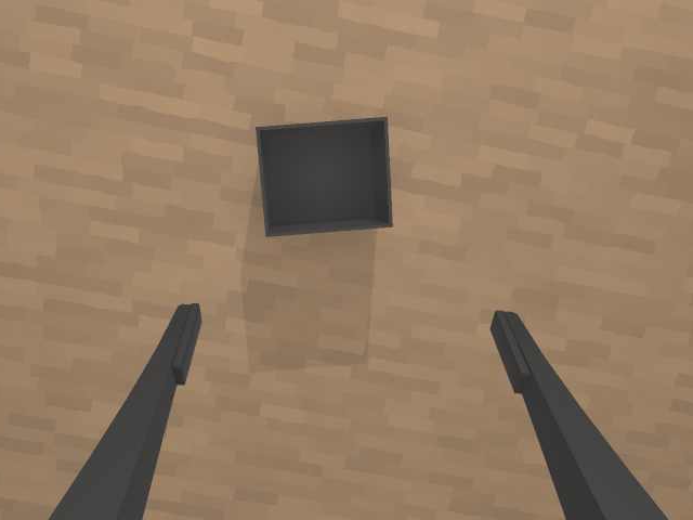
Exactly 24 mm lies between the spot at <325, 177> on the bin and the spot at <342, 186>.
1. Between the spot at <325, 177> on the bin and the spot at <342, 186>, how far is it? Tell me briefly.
According to the information above, 24 mm.
